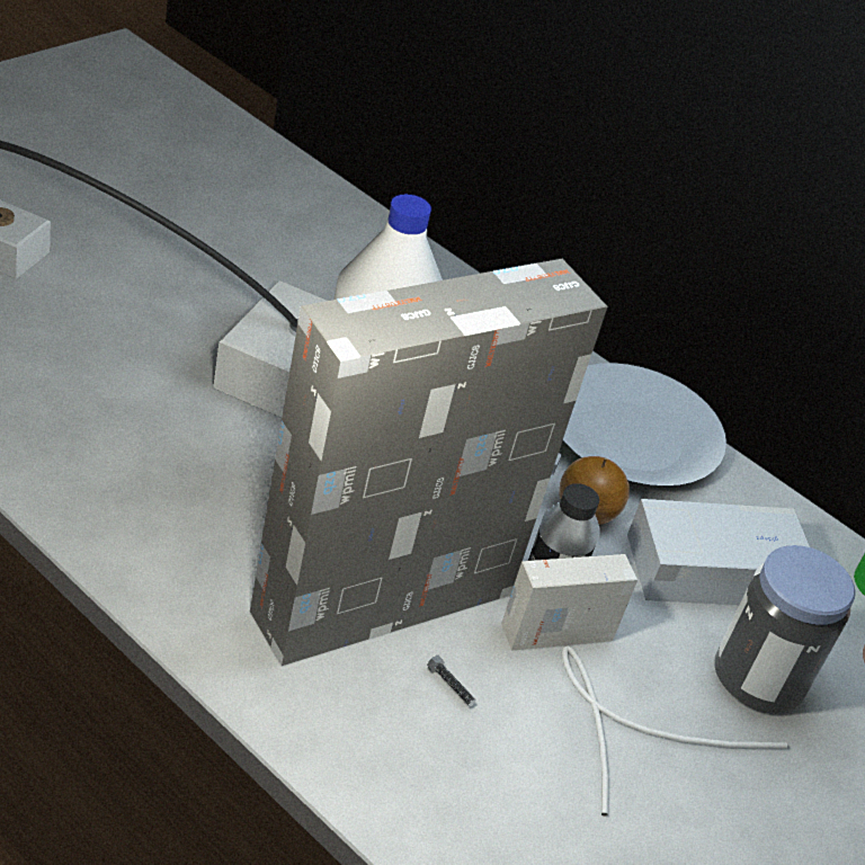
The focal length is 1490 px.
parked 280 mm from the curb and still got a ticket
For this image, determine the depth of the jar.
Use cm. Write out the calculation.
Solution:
Physical span ≈ 13.7 cm
Edge pixels: (747, 704), (822, 553)
Span in pixels = sqrt((822 - 747)^2 + (704 - 553)^2) = 169 px
Distance from the camera = focal length * physical span / span in pixels = 1490 * 13.7 / 169 = 120.8 cm
